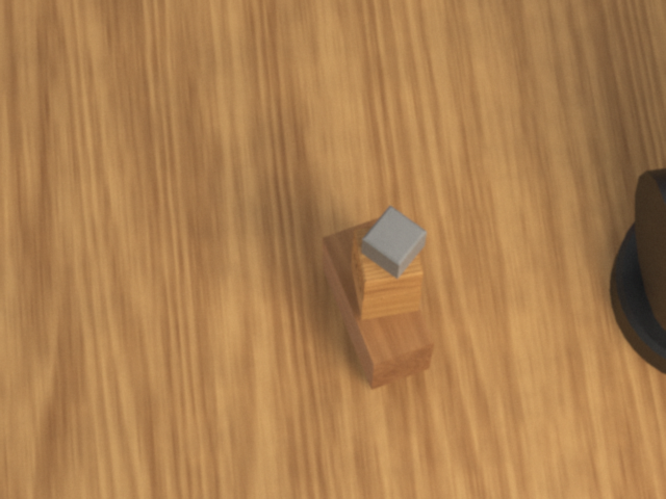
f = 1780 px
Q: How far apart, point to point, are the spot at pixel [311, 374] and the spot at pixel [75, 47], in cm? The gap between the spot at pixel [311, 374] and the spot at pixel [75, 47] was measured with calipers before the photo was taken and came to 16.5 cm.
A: 16.5 cm
